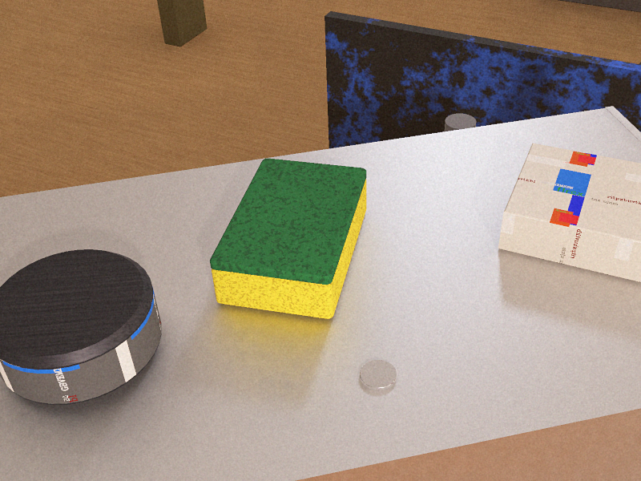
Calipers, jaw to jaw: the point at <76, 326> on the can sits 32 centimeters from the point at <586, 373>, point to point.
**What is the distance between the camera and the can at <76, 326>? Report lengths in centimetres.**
46.3 centimetres

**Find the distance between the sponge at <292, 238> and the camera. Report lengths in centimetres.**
52.7 centimetres

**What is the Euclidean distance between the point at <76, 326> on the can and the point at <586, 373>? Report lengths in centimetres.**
32 centimetres

